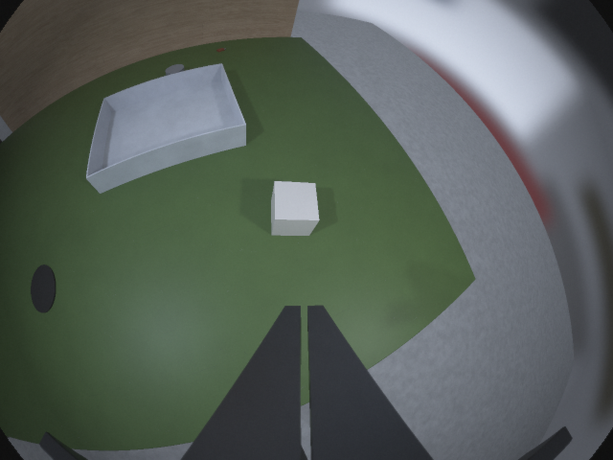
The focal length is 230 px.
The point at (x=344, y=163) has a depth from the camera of 41cm.
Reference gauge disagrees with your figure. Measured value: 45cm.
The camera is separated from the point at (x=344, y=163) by 45cm.
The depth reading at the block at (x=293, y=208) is 31cm.
